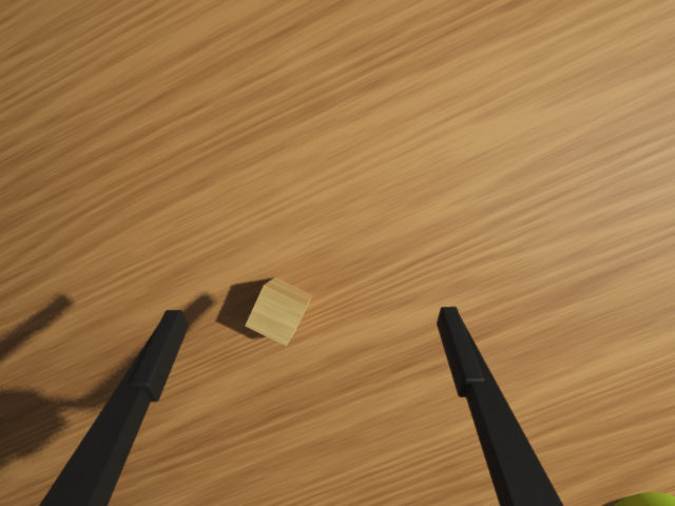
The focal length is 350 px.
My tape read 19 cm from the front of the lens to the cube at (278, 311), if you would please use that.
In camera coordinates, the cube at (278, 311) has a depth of 19 cm.
